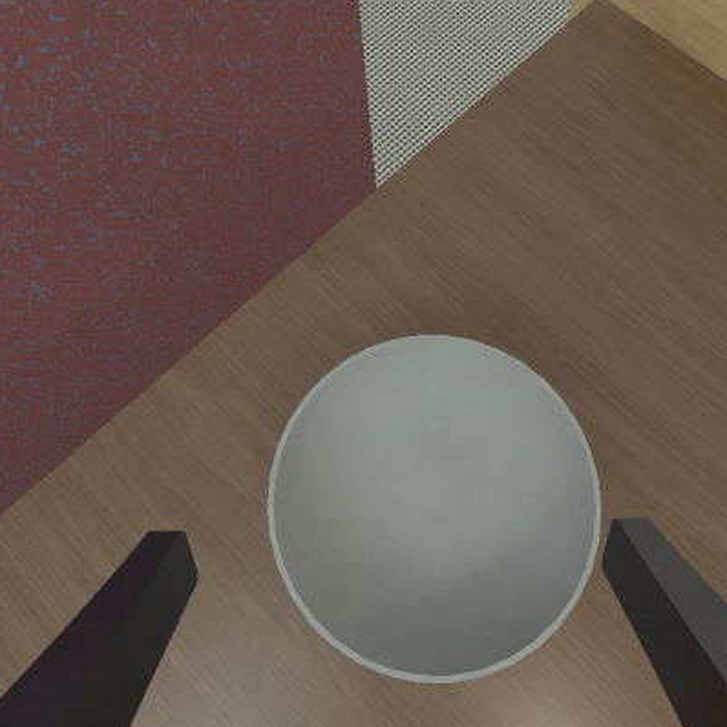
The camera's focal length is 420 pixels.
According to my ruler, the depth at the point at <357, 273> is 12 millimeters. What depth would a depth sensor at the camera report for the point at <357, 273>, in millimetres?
It looks closer to 299 millimeters, so I'd double-check that 12 millimeters.
